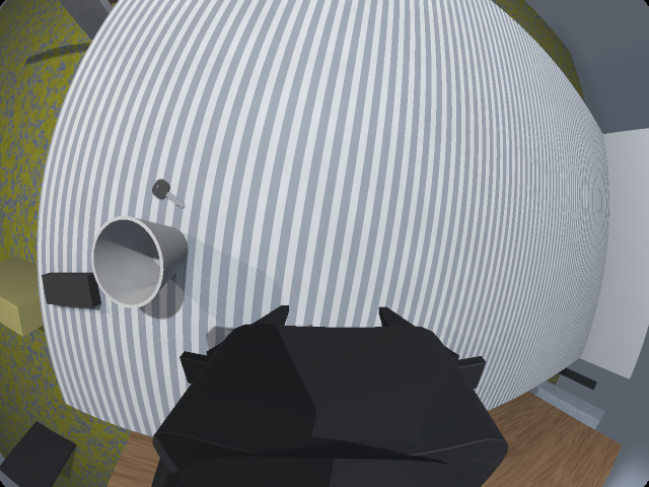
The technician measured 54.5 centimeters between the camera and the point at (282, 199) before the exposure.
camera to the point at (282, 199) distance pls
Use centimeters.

54.5 cm from the camera.

